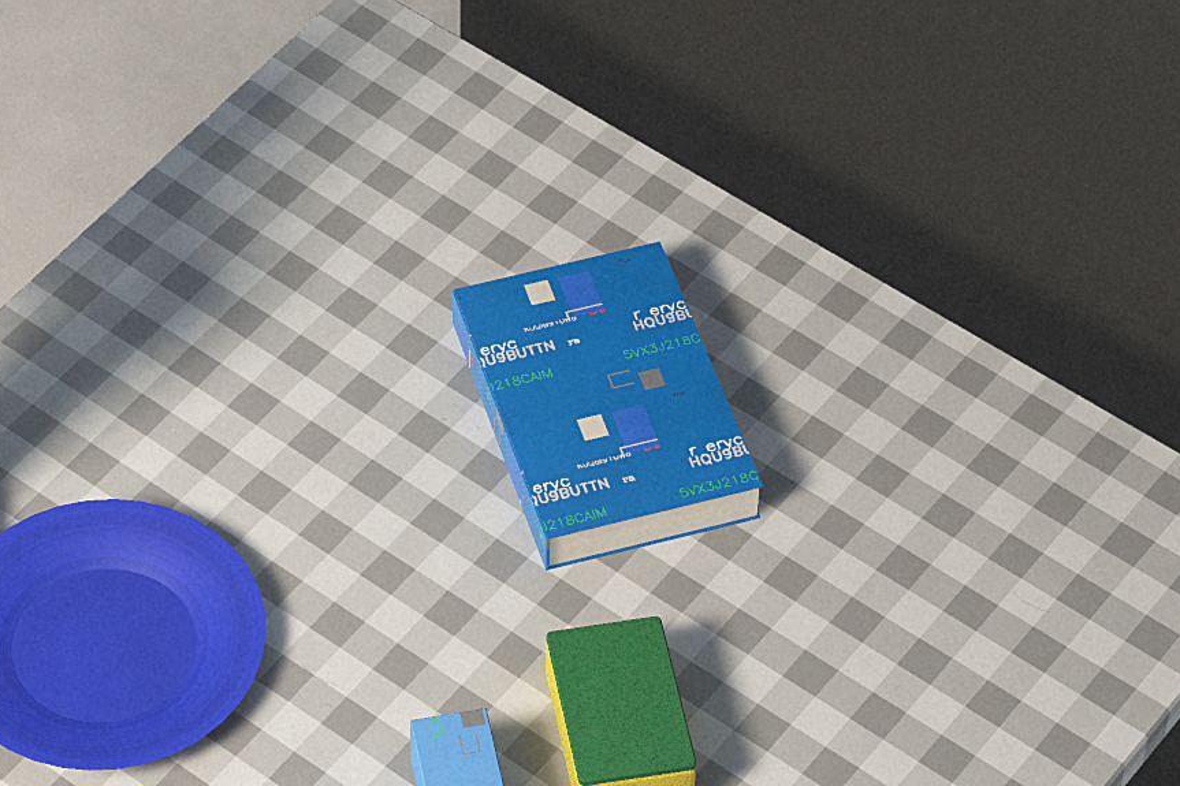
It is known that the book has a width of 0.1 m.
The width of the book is 0.1 m.
